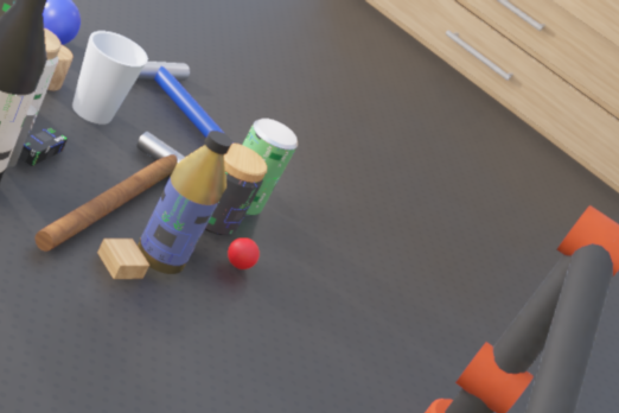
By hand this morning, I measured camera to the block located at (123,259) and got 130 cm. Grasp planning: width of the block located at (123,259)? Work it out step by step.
Distance from the camera ~ 130.0 cm (your figure)
Edge pixels: (102, 258), (145, 258)
Size in the image = 145 - 102 = 43 px
Focal length ~ 1140 px
True size = distance from the camera * size in the image / focal length = 130.0 * 43 / 1140 = 4.9 cm
